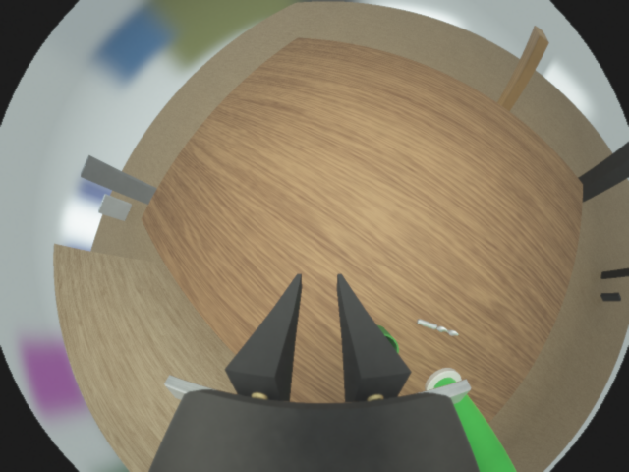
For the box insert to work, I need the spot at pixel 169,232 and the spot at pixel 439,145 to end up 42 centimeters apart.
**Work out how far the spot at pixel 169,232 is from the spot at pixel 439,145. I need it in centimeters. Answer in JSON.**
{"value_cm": 88.8}

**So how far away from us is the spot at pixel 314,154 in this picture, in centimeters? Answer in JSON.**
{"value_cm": 51.9}

